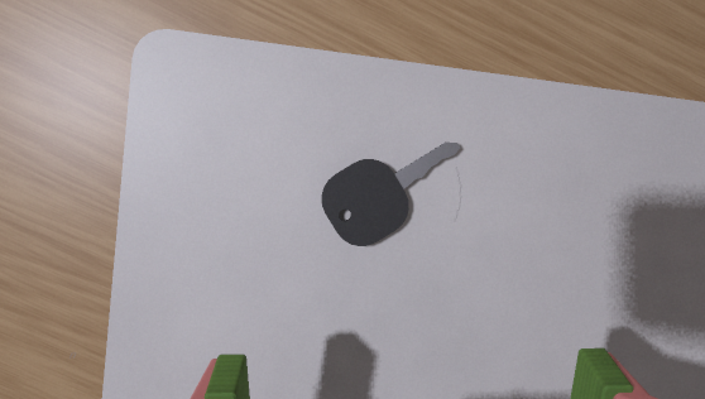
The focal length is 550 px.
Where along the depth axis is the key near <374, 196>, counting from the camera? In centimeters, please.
~17.8 cm
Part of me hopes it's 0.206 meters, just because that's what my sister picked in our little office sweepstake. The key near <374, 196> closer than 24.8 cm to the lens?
Yes
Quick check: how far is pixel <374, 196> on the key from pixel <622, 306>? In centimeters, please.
~9.4 cm
